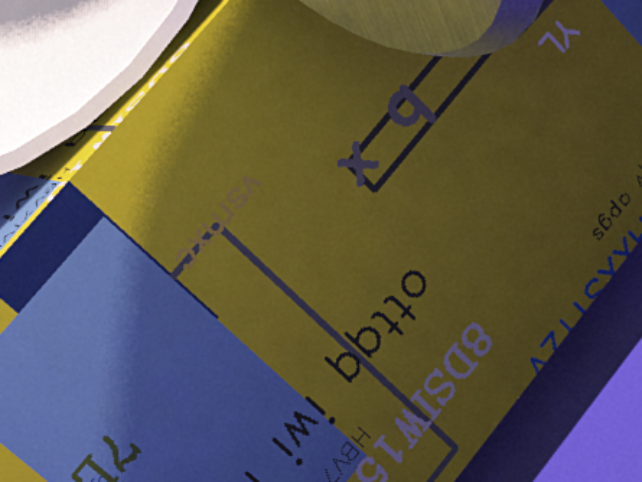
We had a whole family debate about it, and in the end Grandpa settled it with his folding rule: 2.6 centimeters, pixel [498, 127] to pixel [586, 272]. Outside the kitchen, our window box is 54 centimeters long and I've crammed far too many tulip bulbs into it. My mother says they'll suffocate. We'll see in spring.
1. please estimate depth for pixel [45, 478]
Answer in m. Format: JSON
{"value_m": 0.226}
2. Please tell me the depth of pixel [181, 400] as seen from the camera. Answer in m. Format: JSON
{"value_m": 0.232}
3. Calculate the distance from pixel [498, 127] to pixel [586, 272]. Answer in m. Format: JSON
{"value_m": 0.026}
